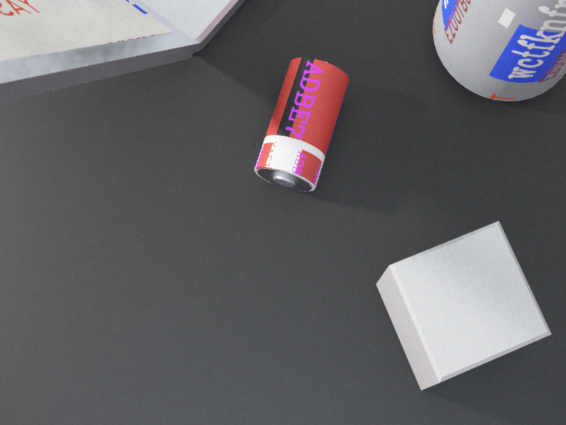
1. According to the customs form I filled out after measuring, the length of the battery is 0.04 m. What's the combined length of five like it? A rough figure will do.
0.2 m
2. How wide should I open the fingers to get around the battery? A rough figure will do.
0.02 m
